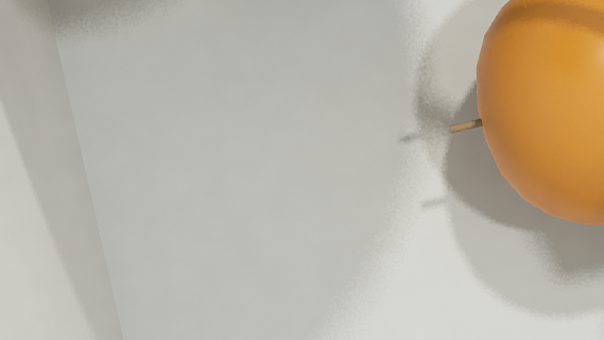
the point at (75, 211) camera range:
62.9 cm
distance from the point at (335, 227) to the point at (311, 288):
2.2 cm
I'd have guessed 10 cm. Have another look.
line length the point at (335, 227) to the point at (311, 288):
2.2 cm
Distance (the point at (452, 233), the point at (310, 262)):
4.9 cm
